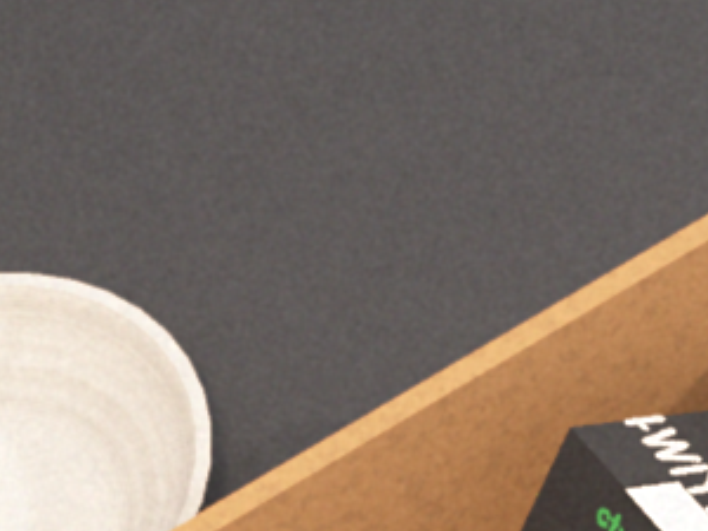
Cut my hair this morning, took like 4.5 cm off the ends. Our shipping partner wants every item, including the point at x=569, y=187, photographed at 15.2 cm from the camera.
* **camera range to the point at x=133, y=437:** 56.1 cm.
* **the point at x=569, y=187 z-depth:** 59.9 cm.
